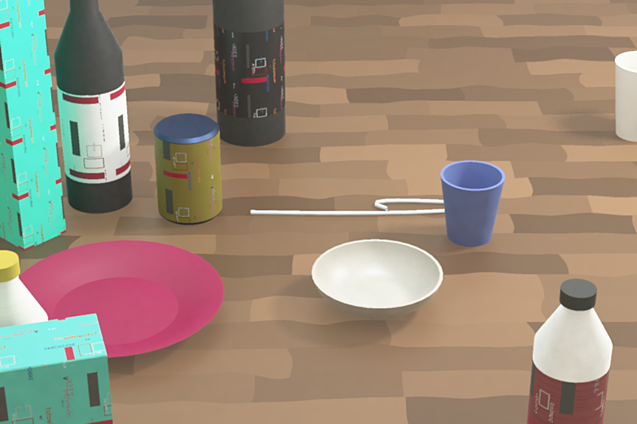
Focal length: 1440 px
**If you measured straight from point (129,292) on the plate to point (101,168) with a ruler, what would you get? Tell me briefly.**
Somewhere around 19.2 centimetres.

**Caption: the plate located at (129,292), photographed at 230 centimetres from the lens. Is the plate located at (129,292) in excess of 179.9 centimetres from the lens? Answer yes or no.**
yes

